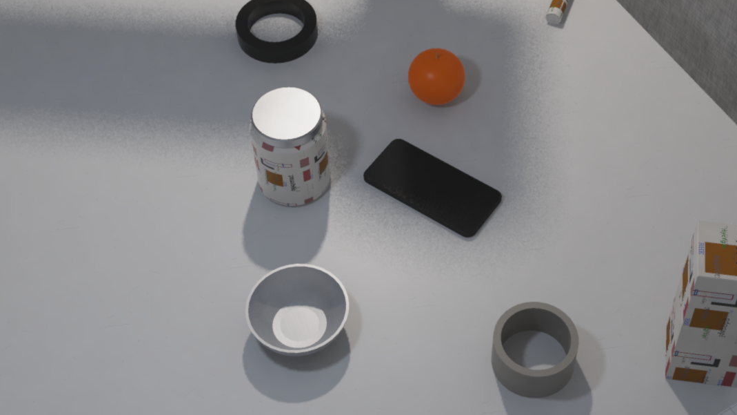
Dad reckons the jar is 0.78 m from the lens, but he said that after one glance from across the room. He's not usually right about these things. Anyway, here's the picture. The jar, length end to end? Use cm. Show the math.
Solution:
Distance ≈ 149.7 cm
Opposite edges: (284, 87), (295, 205)
Size in pixels = √((295 − 284)² + (205 − 87)²) = 119 px
Focal length ≈ 1270 px
Real size = distance × size in pixels ÷ focal length = 149.7 × 119 ÷ 1270 = 14.0 cm
